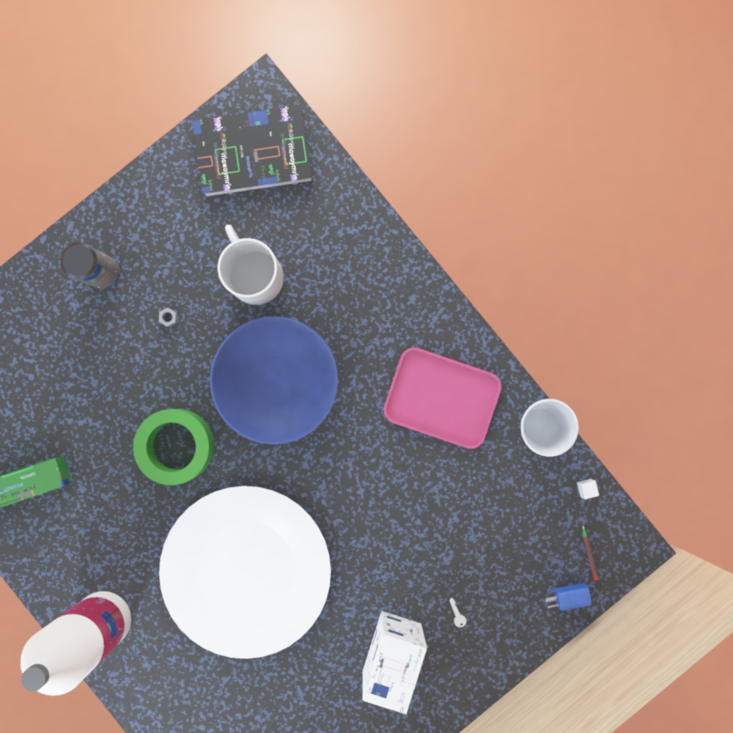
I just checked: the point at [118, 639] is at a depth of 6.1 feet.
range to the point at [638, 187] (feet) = 9.2
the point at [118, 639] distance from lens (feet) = 6.1
